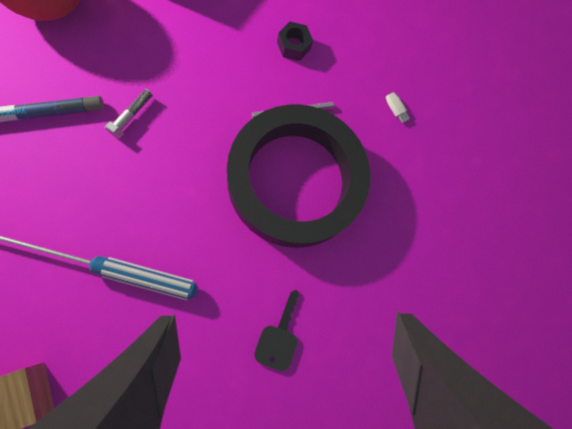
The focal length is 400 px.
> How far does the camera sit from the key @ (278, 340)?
287 millimeters
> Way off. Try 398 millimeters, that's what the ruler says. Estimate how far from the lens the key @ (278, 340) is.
398 millimeters
